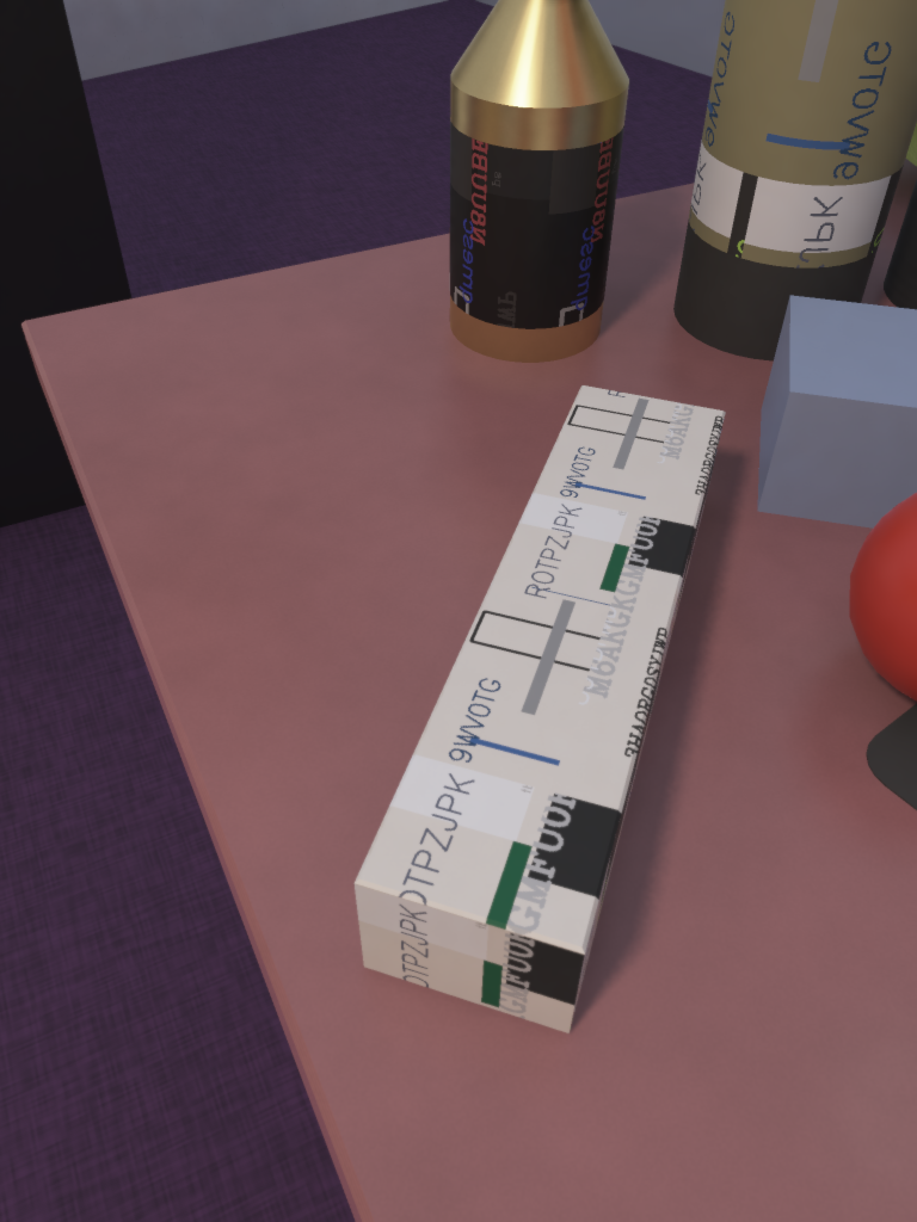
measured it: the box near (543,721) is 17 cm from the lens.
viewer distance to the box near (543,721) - 17 cm
